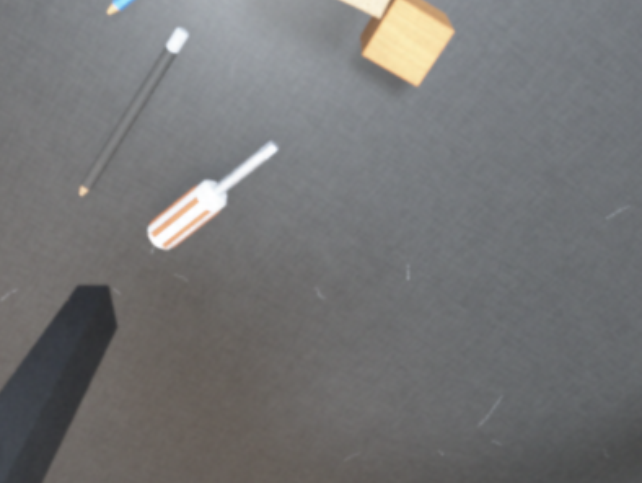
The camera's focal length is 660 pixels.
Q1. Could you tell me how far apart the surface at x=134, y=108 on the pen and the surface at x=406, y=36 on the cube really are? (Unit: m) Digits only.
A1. 0.184

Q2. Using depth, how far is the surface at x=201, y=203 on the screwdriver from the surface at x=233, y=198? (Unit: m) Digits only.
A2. 0.03

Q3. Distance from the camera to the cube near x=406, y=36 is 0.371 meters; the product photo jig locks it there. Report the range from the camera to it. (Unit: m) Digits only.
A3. 0.371

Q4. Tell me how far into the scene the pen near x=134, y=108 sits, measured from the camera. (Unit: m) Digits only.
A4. 0.433

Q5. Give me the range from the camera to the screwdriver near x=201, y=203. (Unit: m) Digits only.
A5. 0.457

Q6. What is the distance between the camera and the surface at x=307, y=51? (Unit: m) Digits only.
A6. 0.417

